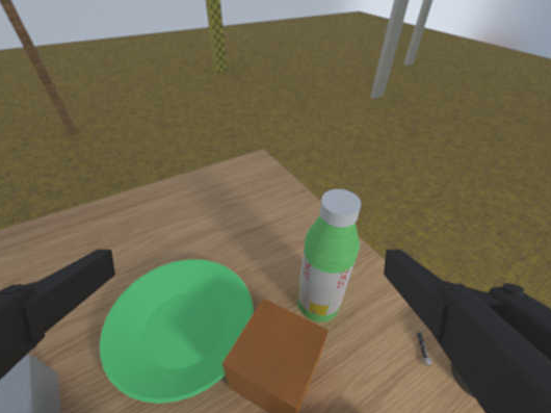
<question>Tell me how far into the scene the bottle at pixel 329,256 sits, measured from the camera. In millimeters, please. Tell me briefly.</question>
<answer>235 millimetres.</answer>
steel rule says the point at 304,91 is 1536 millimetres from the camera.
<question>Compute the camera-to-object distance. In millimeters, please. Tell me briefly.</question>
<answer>The answer is 1536 millimetres.</answer>
